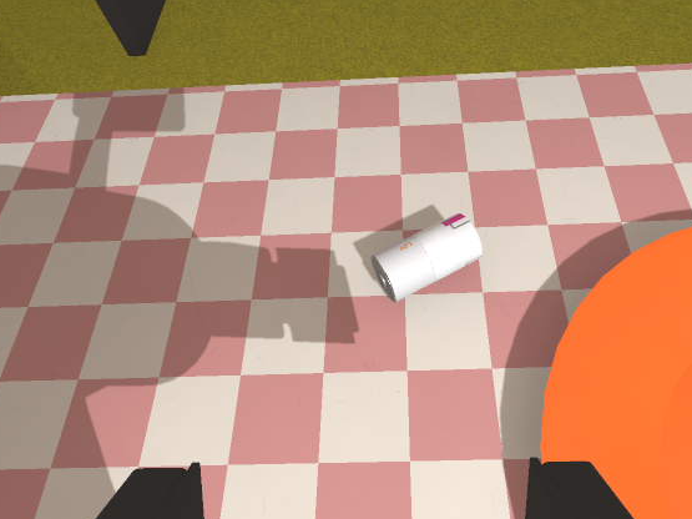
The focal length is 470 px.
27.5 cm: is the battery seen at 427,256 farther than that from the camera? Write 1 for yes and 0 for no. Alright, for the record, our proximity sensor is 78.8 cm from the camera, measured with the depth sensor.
0
